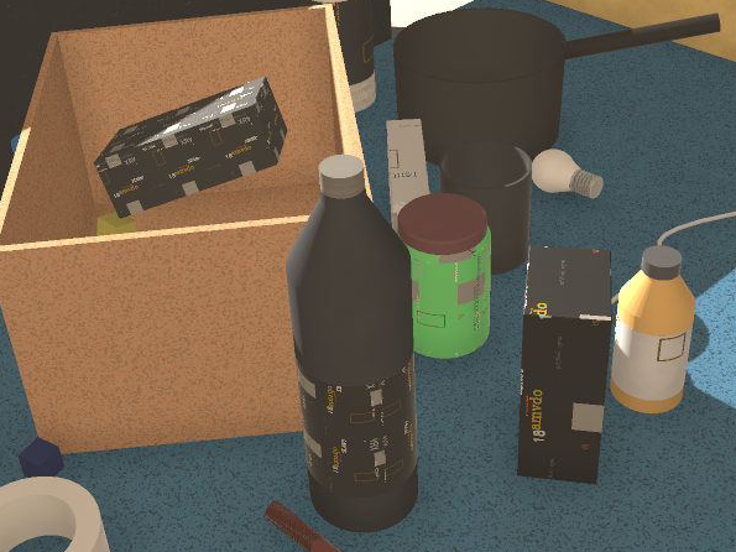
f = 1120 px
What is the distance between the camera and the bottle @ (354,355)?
The depth of the bottle @ (354,355) is 78.1 centimetres.
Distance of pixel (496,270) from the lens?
The depth of pixel (496,270) is 114.3 centimetres.
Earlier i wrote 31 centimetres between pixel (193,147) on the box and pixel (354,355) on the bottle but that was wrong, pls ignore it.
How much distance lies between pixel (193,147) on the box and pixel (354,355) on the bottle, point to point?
The 3D distance between pixel (193,147) on the box and pixel (354,355) on the bottle comes to 32.1 centimetres.
